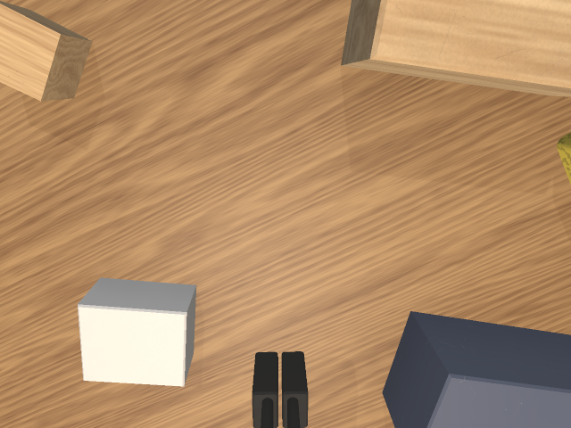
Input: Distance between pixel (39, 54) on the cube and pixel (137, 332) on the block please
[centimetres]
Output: Around 10.8 cm, point to point.
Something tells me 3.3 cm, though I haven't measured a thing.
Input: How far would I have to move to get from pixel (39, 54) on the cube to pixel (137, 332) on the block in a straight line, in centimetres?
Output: That's roughly 10.8 cm.
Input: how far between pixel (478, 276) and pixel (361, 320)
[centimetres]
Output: Estimated: 6 cm.
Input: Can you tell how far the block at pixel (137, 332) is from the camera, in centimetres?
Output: Depth: 15.7 cm.
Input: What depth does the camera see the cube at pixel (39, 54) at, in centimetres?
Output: Estimated at 12.2 cm.
